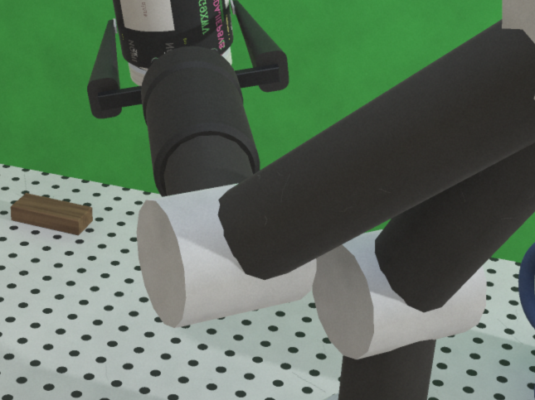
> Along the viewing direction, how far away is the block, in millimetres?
Around 813 millimeters
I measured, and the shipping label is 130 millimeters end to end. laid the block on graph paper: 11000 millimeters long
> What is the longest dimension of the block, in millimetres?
11000 millimeters can't be right. It looks like about 61 millimeters.
